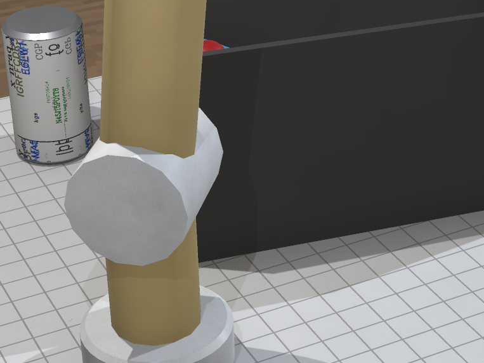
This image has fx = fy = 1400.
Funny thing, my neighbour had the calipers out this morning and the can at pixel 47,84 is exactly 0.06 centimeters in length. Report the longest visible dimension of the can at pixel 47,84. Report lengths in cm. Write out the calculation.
0.06 centimeters can't be right, so I'll go by the picture.
Distance ~ 118.1 cm
Edge pixels: (39, 6), (57, 164)
Apparent size = sqrt((57 - 39)**2 + (164 - 6)**2) = 159 px
True size = distance * apparent size / focal length = 118.1 * 159 / 1400 = 13.4 cm
